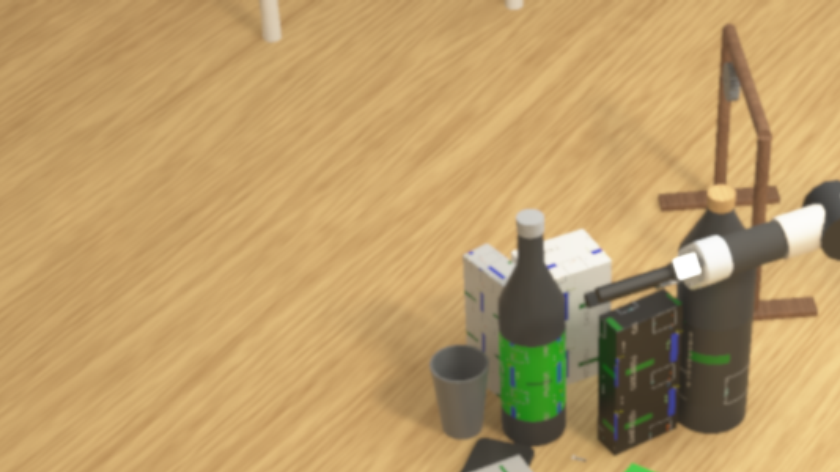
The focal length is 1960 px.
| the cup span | 0.11 metres |
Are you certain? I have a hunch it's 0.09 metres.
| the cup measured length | 0.11 metres |
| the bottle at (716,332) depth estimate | 2.19 metres |
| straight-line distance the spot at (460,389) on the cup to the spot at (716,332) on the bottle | 0.3 metres |
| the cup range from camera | 2.24 metres |
